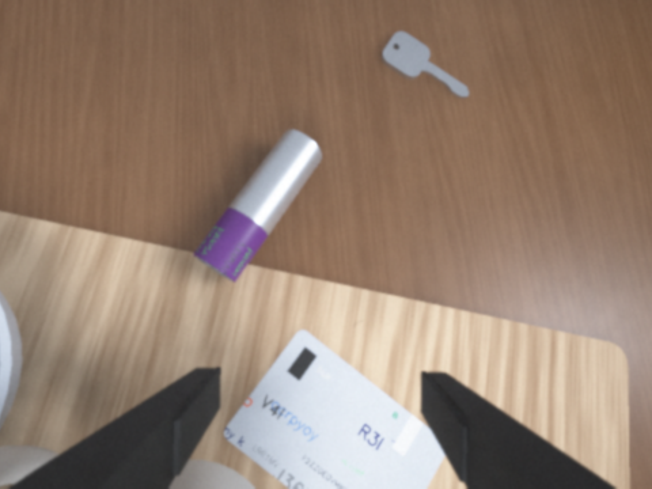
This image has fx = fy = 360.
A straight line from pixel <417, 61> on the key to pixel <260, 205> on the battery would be 0.128 m long.
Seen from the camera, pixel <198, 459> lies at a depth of 0.144 m.
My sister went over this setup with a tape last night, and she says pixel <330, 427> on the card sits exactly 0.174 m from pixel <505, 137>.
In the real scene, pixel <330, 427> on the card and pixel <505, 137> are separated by 0.174 m, point to point.
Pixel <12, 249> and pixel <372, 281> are 0.151 m apart.
